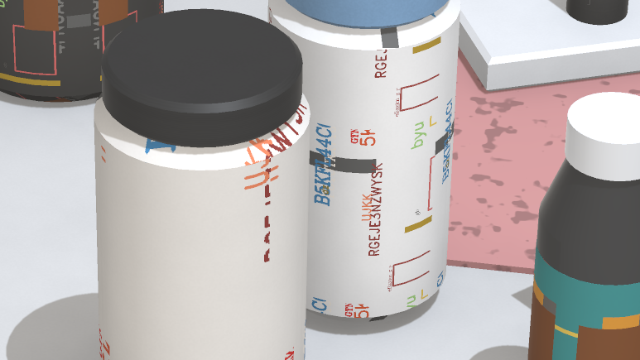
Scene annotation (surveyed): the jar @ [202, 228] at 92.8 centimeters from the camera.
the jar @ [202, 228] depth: 92.8 centimeters.
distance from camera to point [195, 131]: 91.1 centimeters.
